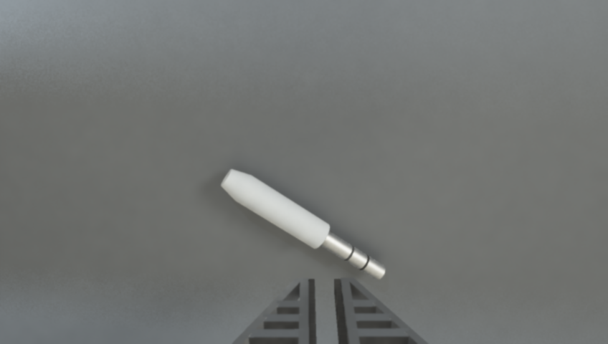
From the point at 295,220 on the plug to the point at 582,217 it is 0.109 m.
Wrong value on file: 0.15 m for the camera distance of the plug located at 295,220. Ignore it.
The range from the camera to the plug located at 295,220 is 0.148 m.
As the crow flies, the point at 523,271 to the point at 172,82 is 0.153 m.
